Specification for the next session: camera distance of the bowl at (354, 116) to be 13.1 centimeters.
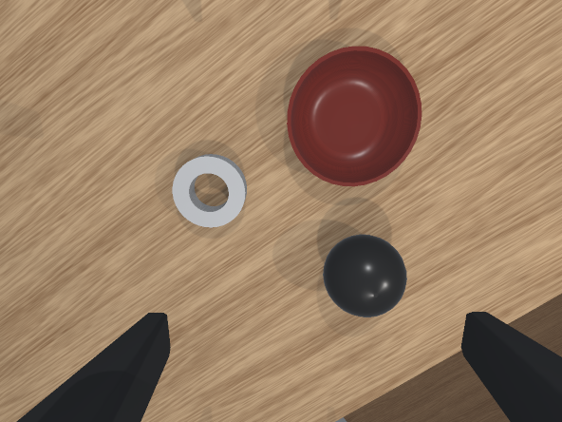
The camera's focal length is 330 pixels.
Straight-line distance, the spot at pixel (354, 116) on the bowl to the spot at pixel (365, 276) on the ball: 12.7 centimeters.
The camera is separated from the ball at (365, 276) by 24.2 centimeters.
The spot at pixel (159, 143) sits 27.6 centimeters from the camera.
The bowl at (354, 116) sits 27 centimeters from the camera.
